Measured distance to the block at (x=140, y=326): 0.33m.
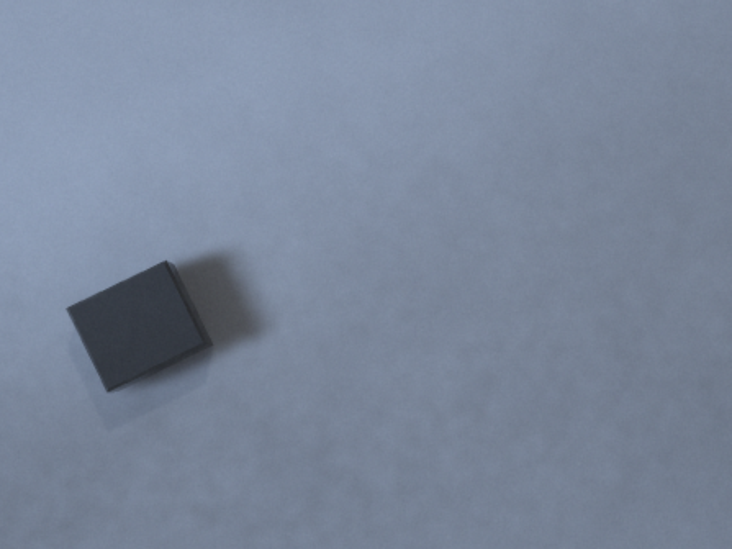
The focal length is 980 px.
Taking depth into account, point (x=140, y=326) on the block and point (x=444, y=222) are 0.112m apart.
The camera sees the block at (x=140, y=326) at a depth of 0.33m.
